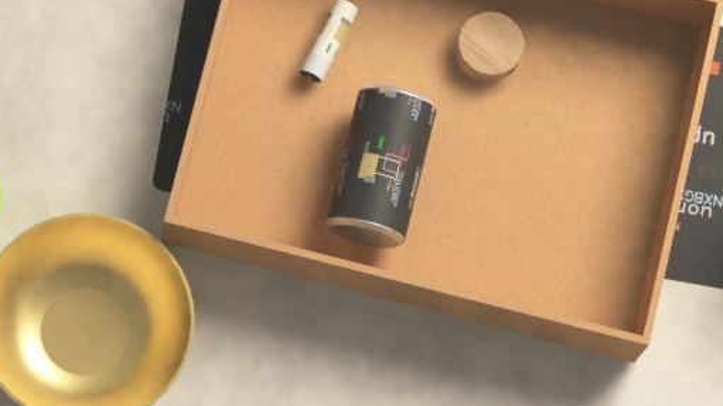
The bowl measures 17 centimetres across.
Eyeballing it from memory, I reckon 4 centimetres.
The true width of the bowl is 17 centimetres.
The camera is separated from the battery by 295 centimetres.
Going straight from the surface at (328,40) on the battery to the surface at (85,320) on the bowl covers 31 centimetres.
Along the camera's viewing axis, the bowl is 291 centimetres out.
